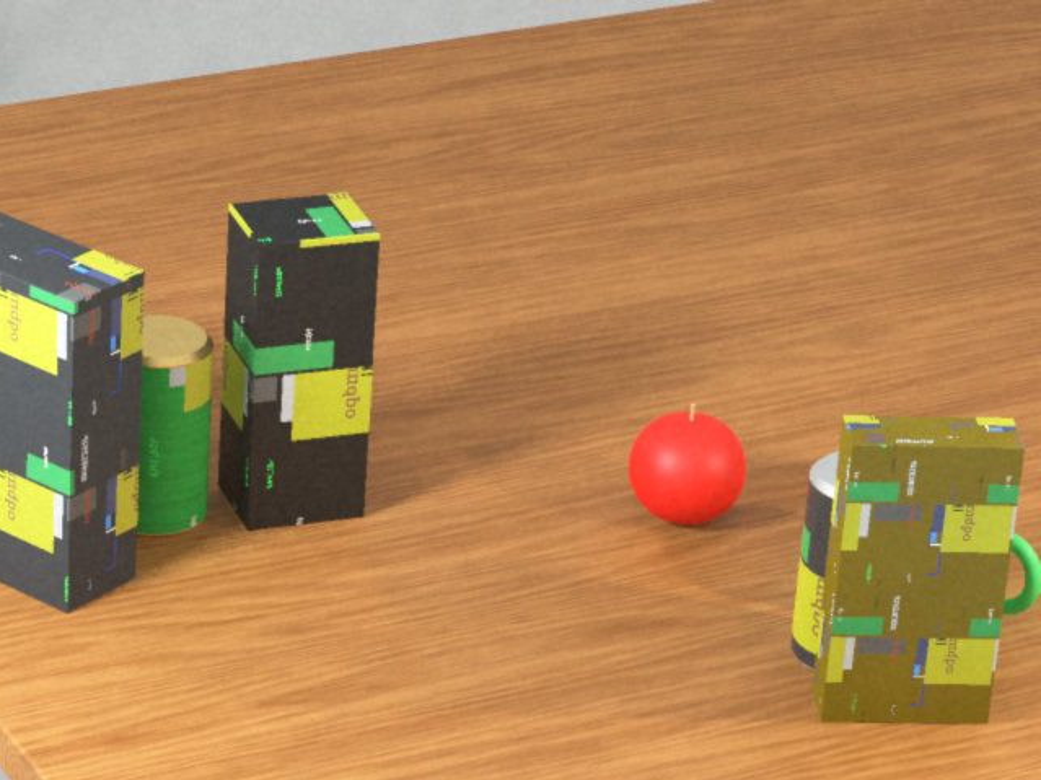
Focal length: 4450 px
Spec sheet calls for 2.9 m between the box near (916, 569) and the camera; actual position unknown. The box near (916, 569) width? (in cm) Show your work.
Distance from the camera: about 250.8 cm
Endpoints: (826, 560), (1006, 580)
Apparent size = sqrt((1006 - 826)^2 + (580 - 560)^2) = 181 px
True size = distance from the camera * apparent size / focal length = 250.8 * 181 / 4450 = 10.2 cm
